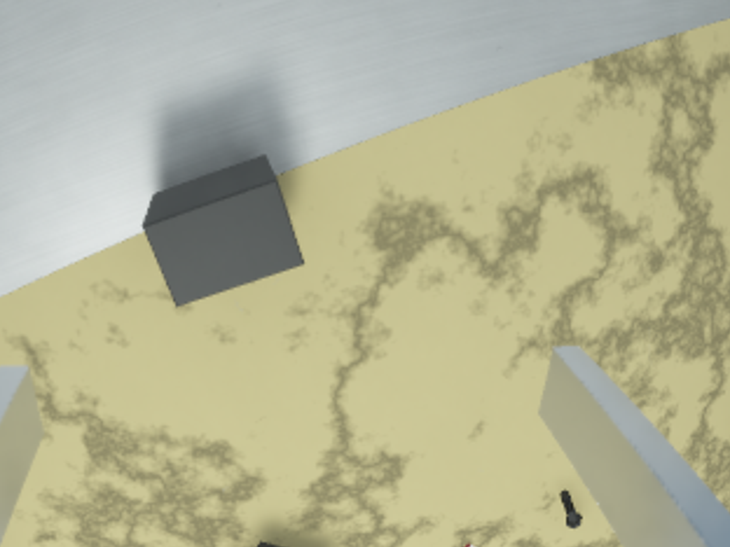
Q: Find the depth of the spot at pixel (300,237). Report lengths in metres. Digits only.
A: 0.254
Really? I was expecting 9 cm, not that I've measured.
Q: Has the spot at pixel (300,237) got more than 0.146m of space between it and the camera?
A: yes
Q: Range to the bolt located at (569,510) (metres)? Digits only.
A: 0.343
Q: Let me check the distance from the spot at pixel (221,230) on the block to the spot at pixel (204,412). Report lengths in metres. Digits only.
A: 0.109
